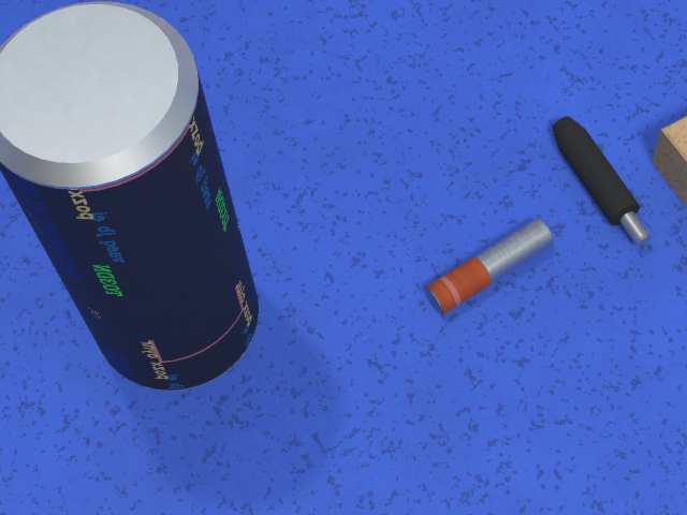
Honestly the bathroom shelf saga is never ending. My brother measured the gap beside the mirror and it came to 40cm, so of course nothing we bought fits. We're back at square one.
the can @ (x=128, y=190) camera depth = 30cm.
